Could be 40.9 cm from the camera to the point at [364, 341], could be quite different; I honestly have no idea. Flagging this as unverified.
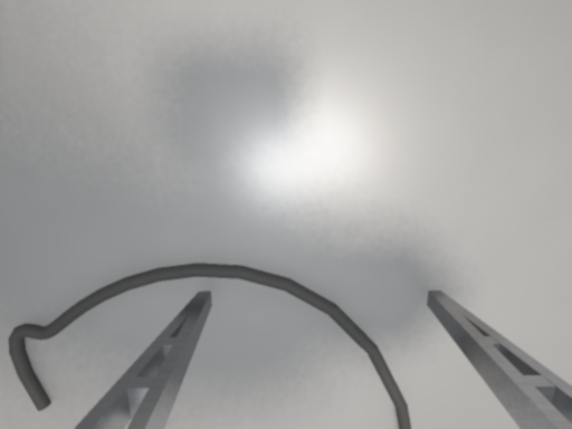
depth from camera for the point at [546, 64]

Approximately 9.8 cm

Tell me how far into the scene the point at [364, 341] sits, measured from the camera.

Approximately 11.5 cm

